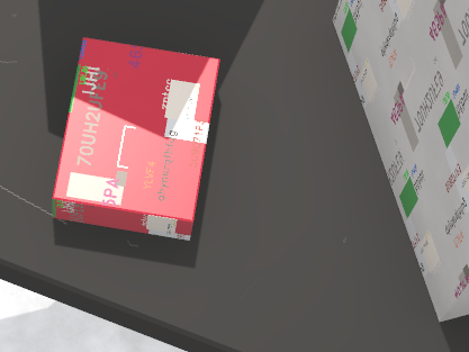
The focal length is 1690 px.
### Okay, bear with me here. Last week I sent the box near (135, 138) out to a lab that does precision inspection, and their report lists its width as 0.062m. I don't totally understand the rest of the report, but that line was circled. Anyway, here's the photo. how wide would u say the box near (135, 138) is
From what you told me, 0.062m.

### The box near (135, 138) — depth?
It's 0.751m away.

